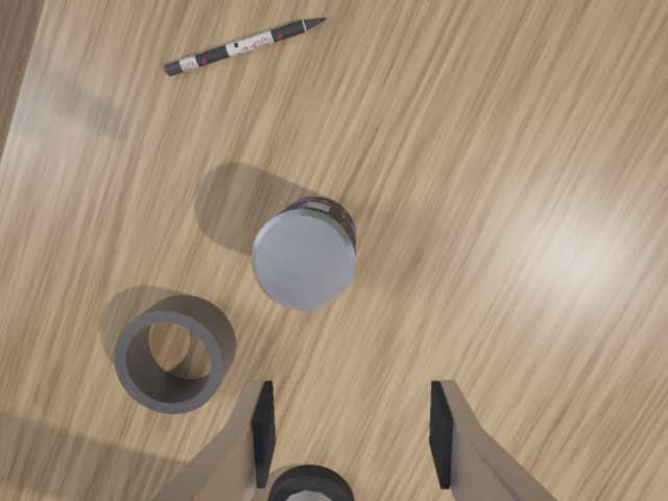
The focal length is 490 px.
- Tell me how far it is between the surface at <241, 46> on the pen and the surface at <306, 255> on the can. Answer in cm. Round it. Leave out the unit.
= 20
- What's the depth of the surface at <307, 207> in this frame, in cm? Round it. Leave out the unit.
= 35
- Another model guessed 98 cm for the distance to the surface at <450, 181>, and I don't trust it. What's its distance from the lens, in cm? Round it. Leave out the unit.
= 44
